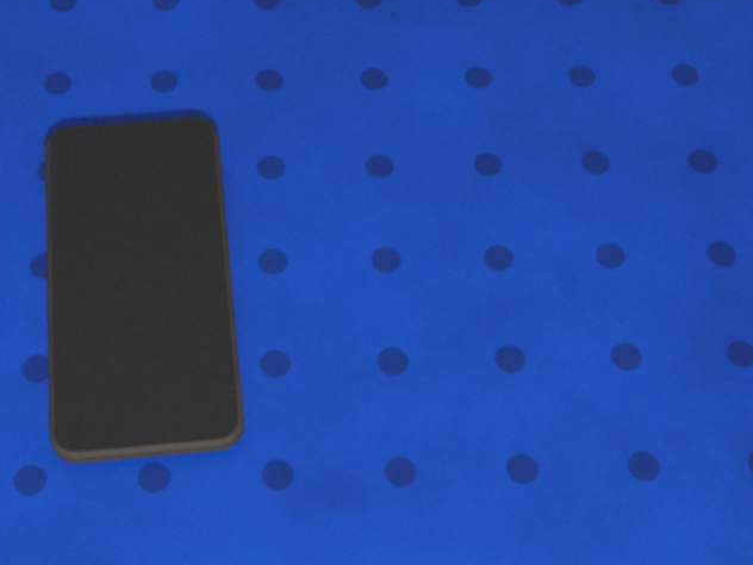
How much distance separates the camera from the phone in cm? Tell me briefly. The phone sits about 53.7 cm away.
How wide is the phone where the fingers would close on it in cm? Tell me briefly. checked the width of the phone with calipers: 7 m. That 7 m doesn't fit this picture. I'd estimate 7 cm.
